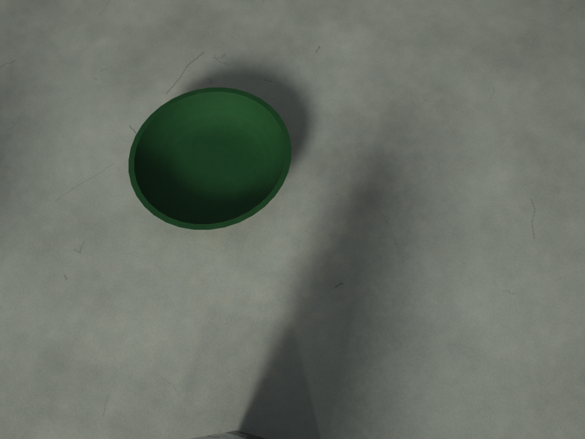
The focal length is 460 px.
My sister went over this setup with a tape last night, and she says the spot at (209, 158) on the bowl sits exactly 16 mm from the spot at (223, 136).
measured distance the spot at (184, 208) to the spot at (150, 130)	50 mm
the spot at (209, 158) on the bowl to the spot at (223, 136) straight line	16 mm
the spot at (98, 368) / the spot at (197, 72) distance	183 mm
